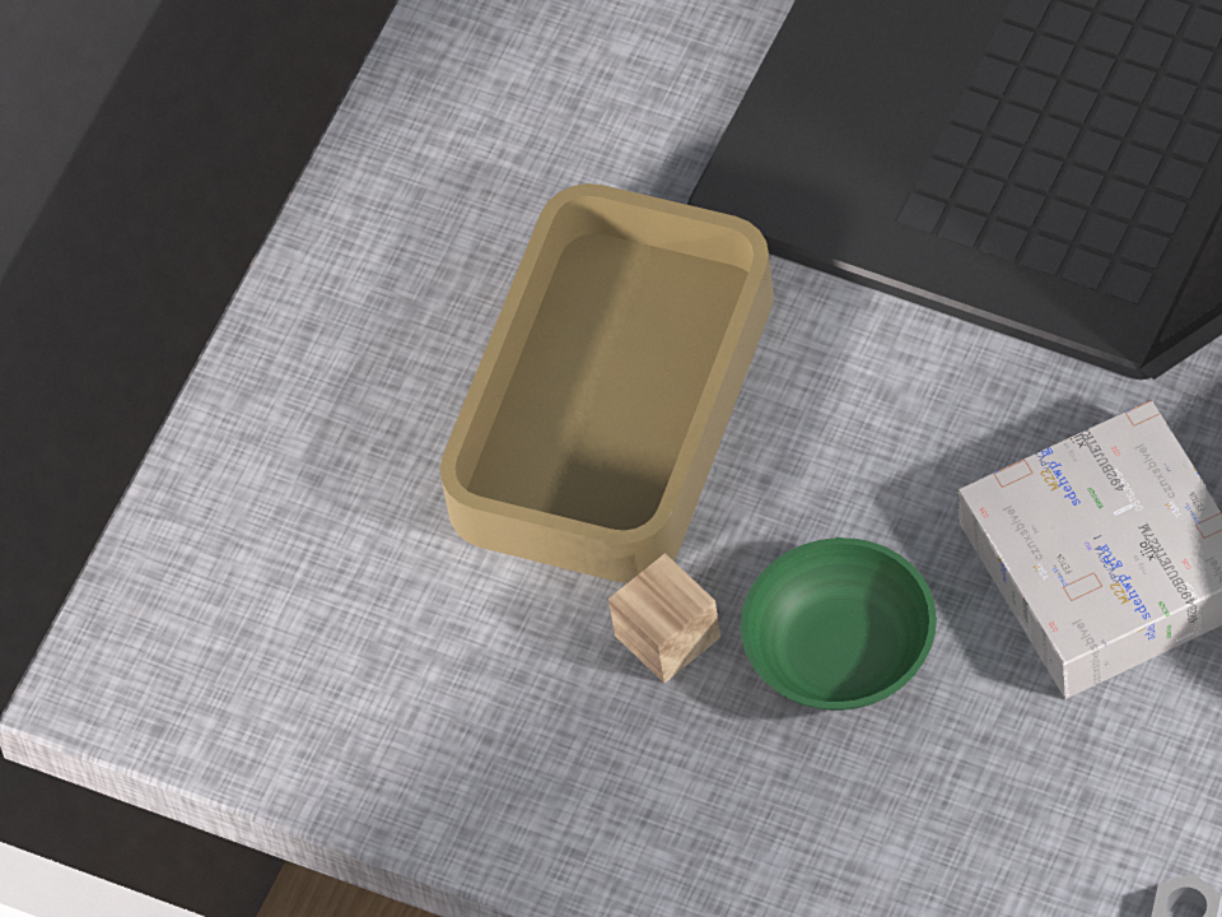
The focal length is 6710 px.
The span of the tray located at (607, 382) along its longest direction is 0.17 m.
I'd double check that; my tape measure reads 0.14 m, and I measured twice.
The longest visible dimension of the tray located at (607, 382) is 0.14 m.
